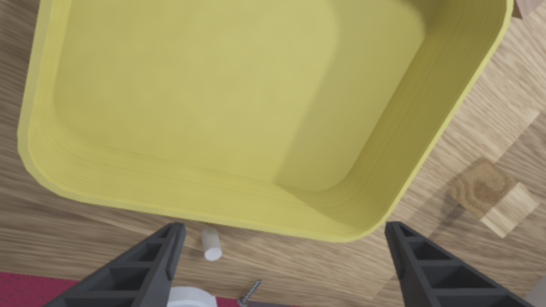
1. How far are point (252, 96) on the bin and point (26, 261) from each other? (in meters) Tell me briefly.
Around 0.24 m.
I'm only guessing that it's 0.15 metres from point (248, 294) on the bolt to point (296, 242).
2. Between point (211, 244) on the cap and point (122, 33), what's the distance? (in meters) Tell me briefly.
They're about 0.19 m apart.
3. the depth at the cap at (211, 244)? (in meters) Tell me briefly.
Its depth is about 0.351 m.
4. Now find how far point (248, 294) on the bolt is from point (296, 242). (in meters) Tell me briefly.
Roughly 0.08 m.
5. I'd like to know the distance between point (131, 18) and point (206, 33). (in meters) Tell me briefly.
0.05 m
